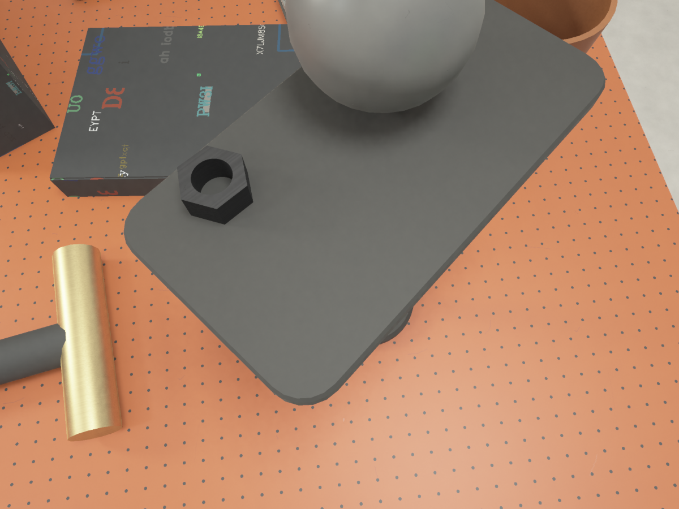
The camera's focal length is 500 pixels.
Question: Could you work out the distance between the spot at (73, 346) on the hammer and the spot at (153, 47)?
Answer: 22.1 centimetres

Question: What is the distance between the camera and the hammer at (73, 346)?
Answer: 27.7 centimetres

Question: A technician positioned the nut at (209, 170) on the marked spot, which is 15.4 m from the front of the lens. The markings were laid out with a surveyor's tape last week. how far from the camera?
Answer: Roughly 15.4 centimetres. The 15.4 m figure must have the wrong number or unit.

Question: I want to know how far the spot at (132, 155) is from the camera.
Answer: 33 centimetres

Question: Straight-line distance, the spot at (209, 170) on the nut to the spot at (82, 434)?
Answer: 18.7 centimetres

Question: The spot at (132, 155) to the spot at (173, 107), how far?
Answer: 4.5 centimetres

